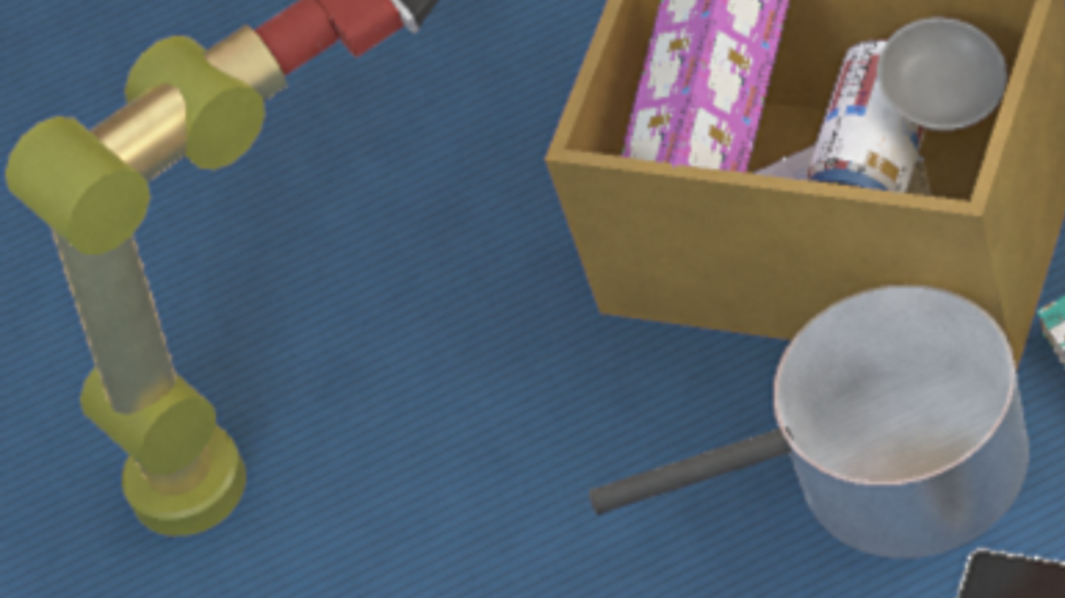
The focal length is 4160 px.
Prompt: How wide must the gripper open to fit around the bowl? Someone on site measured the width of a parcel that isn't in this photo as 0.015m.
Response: I'd estimate 0.11m.

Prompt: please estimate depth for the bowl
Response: It's about 3.53m away.

